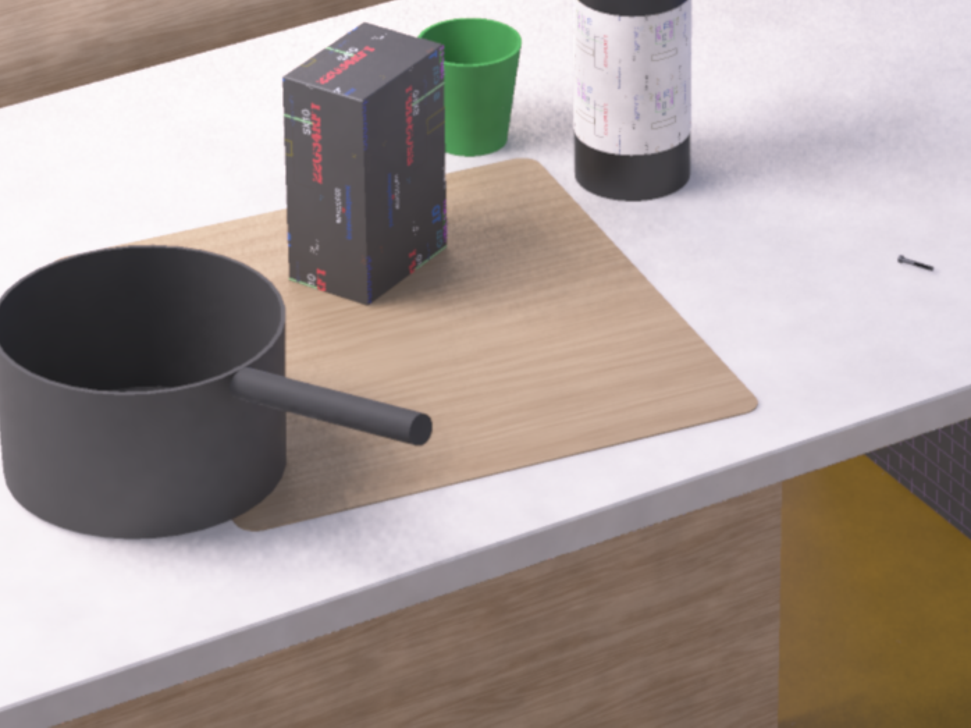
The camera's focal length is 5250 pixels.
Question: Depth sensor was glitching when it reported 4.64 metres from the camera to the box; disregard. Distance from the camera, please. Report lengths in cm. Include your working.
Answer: Real size ~ 20.1 cm
Edge pixels: (361, 24), (370, 302)
Size in the image = sqrt((370 - 361)**2 + (302 - 24)**2) = 278 px
Distance = focal length * real size / size in the image = 5250 * 20.1 / 278 = 379.6 cm
